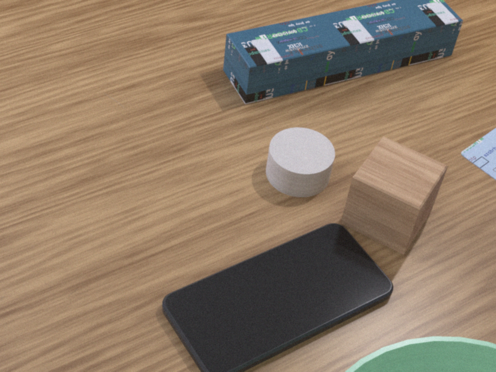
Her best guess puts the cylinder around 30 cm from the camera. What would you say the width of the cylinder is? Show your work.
Distance from the camera ~ 62.3 cm
Opposite edges: (268, 156), (331, 168)
Apparent size = sqrt((331 - 268)**2 + (168 - 156)**2) = 64 px
Focal length ~ 860 px
True size = distance from the camera * apparent size / focal length = 62.3 * 64 / 860 = 4.6 cm
